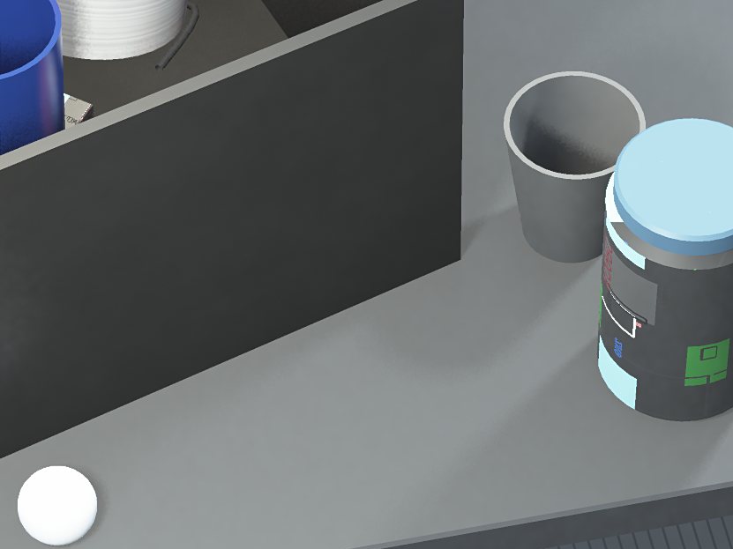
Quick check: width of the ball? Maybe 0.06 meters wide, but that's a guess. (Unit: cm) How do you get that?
Distance from the camera ≈ 206.3 cm
Edge pixels: (18, 505), (96, 505)
Size in the image = 96 - 18 = 78 px
Focal length ≈ 4130 px
Real size = distance from the camera × size in the image / focal length = 206.3 × 78 / 4130 = 3.9 cm
